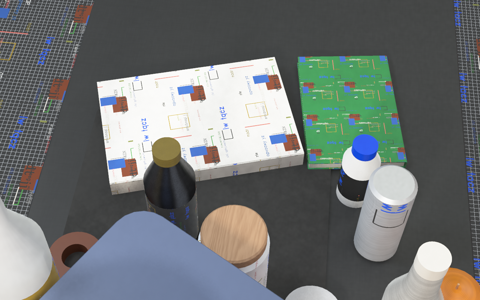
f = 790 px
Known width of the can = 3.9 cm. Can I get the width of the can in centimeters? 3.9 cm
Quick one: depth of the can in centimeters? 64.2 cm
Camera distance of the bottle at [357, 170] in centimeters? 69.9 cm
